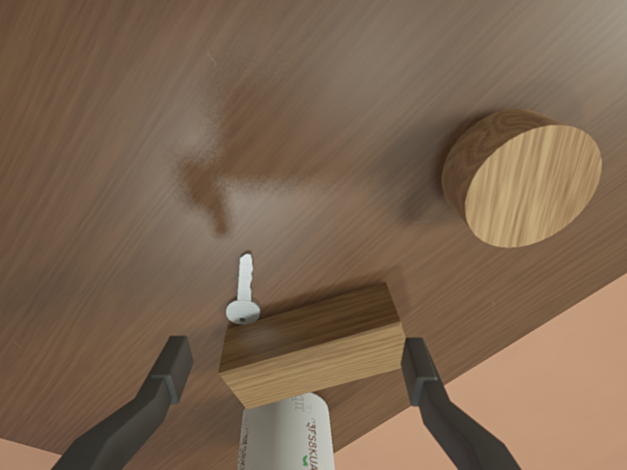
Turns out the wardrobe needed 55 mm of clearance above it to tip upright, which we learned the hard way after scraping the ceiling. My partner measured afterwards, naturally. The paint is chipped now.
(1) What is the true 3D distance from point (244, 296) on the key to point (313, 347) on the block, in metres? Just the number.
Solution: 0.051
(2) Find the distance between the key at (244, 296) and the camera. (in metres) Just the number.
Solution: 0.208
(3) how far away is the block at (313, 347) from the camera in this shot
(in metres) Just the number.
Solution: 0.19
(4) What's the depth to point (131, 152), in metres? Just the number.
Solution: 0.16
